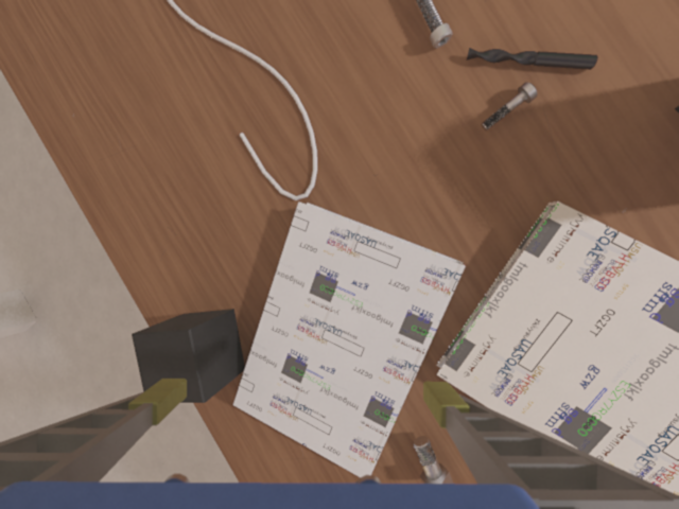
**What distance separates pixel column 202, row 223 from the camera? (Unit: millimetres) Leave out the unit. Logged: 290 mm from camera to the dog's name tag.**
270

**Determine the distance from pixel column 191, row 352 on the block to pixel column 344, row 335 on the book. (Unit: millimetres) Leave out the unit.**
106

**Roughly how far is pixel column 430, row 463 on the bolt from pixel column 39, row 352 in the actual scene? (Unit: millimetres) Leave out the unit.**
1869

